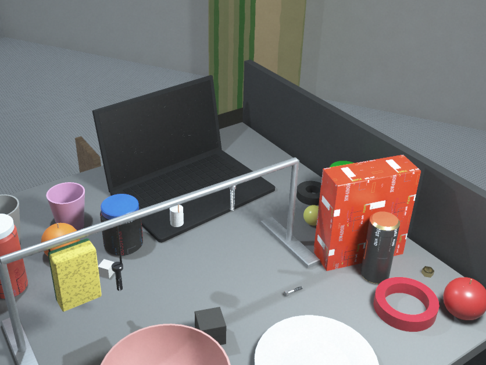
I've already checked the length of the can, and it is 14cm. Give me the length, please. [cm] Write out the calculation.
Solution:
Actual size = 14.0 cm (your figure)
No estimate is needed, so the answer is 14.0 cm.
